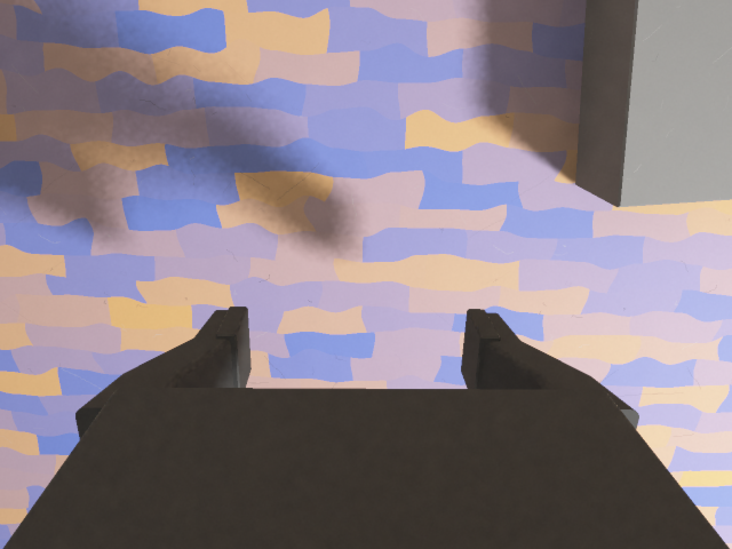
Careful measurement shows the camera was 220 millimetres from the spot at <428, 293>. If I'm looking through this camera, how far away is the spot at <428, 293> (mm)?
220 millimetres.
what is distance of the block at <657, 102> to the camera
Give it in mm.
157 millimetres.
